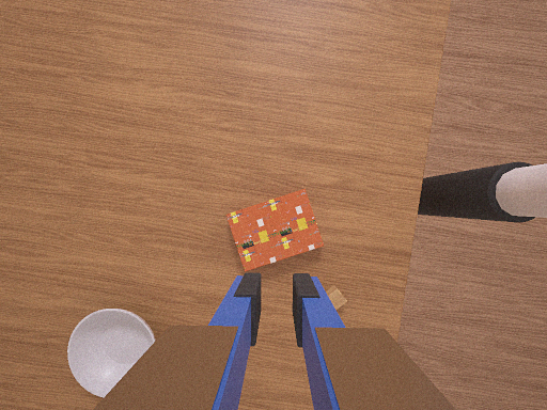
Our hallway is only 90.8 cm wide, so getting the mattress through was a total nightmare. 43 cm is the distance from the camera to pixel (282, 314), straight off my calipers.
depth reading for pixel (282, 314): 43 cm
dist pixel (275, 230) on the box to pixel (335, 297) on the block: 13.4 cm
